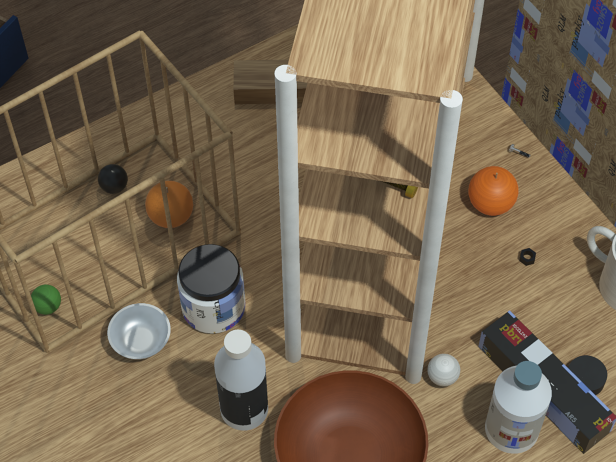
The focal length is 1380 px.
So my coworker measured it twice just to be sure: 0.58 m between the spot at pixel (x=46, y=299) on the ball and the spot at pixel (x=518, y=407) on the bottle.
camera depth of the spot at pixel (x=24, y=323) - 1.68 m
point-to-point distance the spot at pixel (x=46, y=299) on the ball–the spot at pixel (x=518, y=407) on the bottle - 0.58 m
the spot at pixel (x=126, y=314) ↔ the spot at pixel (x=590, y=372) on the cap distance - 0.56 m
